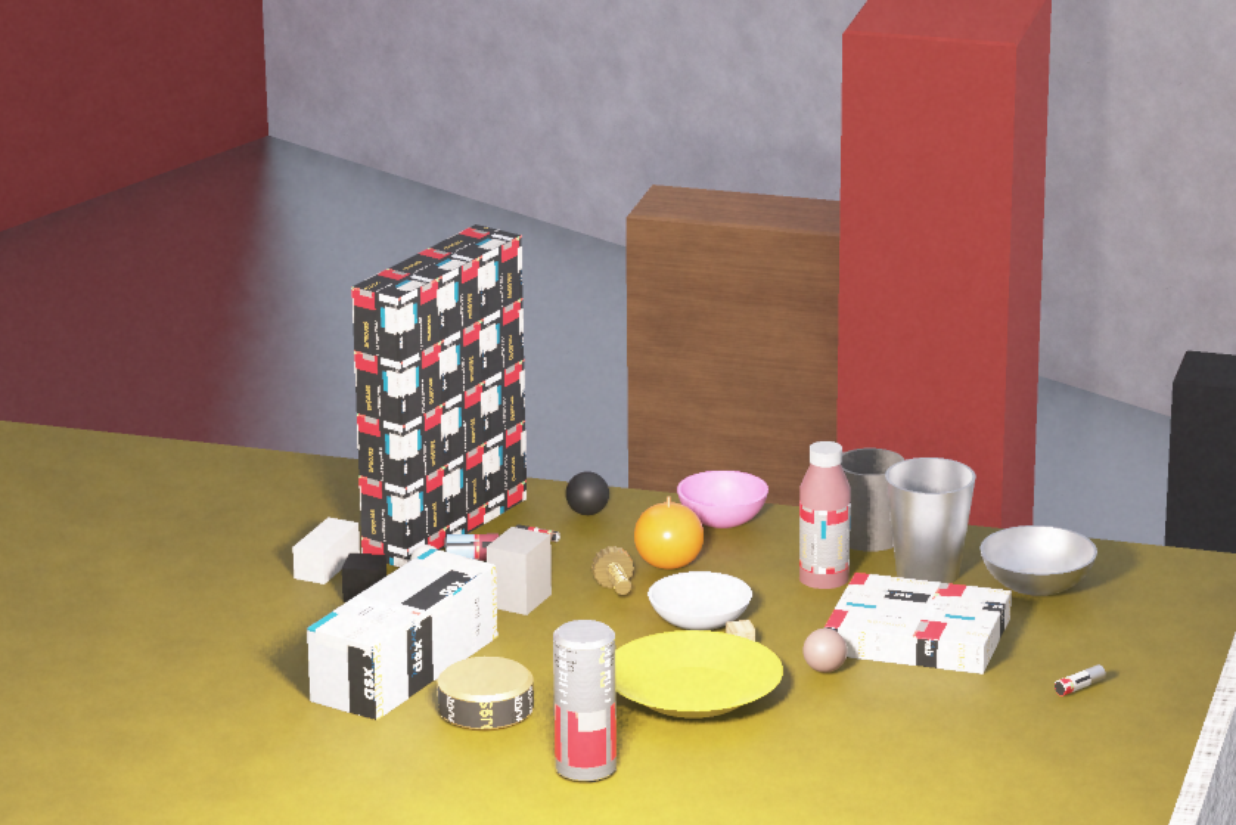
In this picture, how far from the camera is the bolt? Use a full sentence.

The camera depth at the bolt is 3.97 metres.

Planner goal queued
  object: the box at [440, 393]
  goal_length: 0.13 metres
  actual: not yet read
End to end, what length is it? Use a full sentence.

The span of the box at [440, 393] along its longest direction is 0.29 metres.

